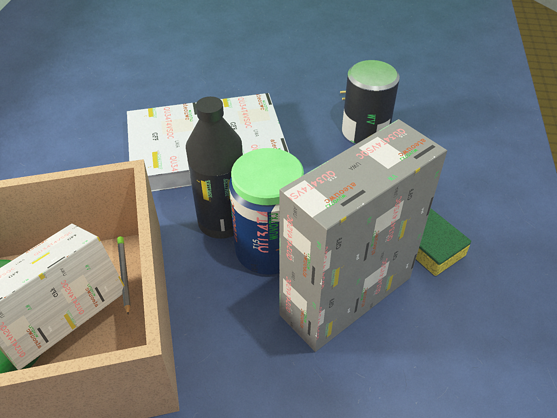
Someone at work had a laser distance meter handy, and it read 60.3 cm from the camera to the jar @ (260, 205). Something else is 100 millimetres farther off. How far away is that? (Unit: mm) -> It works out to 703 millimetres.
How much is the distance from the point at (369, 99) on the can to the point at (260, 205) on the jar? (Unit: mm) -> I get 283 millimetres.
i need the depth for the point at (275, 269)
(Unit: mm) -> It's 680 millimetres away.
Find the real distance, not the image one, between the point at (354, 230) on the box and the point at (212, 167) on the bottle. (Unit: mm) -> I get 209 millimetres.
